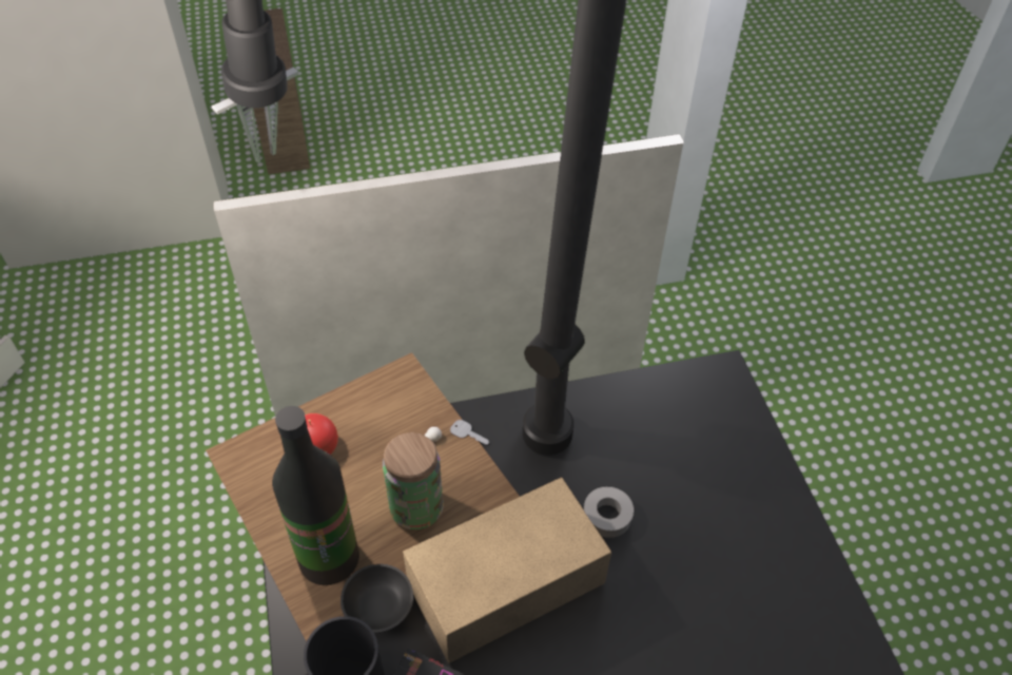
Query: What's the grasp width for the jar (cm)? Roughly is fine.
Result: 7cm
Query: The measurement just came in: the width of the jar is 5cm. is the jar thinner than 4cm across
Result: nope
